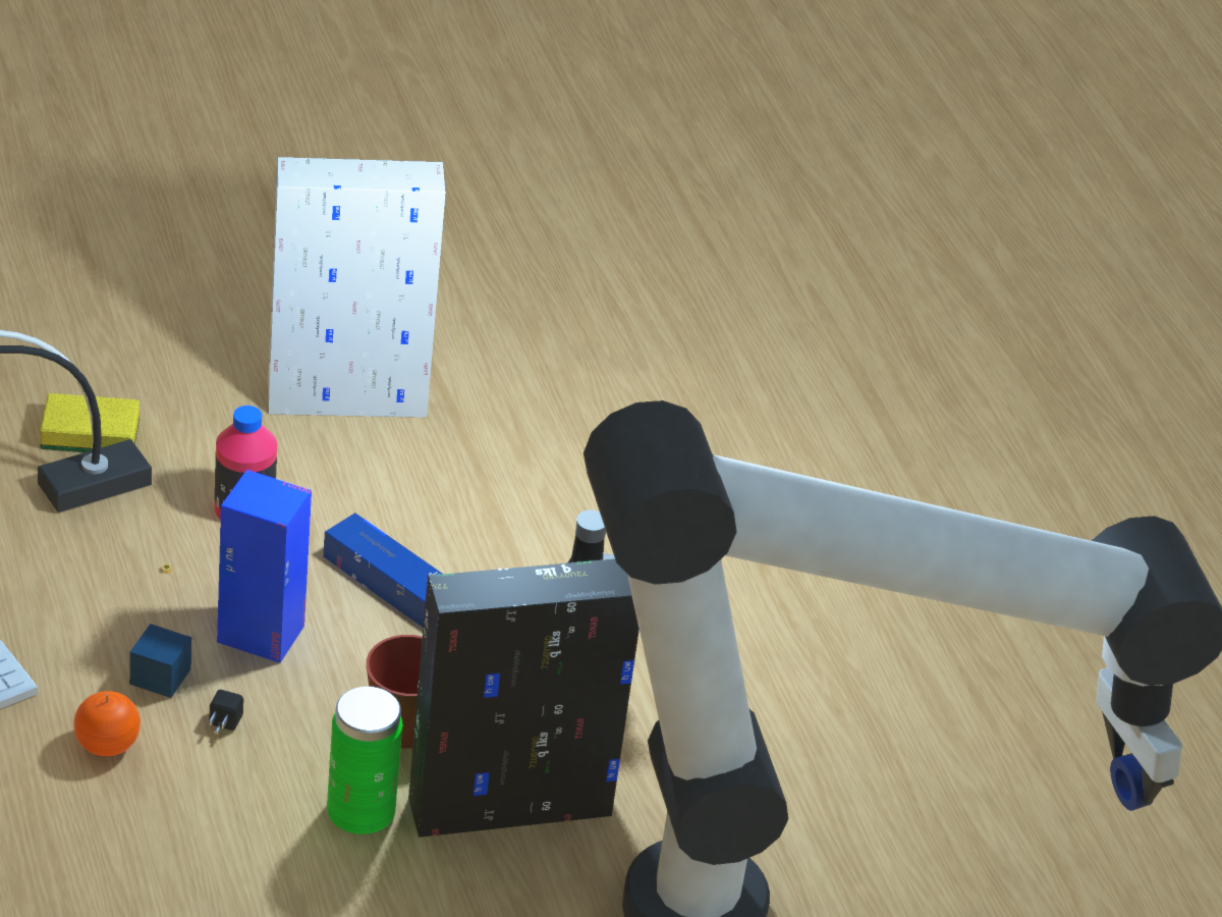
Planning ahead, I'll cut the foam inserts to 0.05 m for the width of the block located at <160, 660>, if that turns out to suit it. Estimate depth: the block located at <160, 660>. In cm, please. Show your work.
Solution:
Actual size ≈ 6.6 cm
Opposite edges: (130, 650), (190, 670)
Apparent size = √((190 − 130)² + (670 − 650)²) = 63 px
Focal length ≈ 3120 px
Depth = focal length × actual size / apparent size = 3120 × 6.6 / 63 = 326.9 cm
